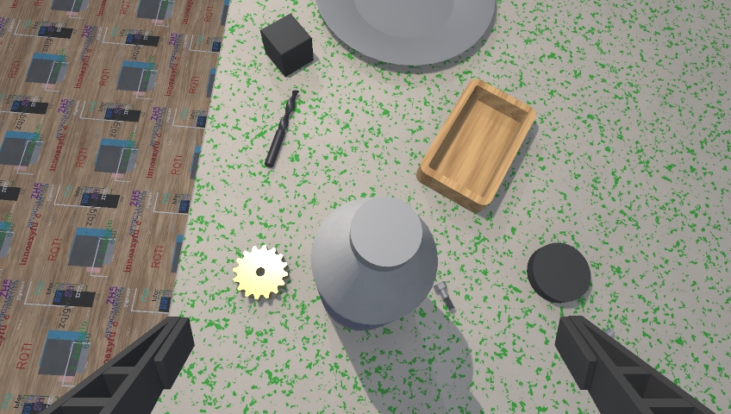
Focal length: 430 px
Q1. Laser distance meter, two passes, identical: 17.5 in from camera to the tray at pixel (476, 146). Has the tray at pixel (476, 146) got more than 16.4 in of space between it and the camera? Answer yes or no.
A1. yes

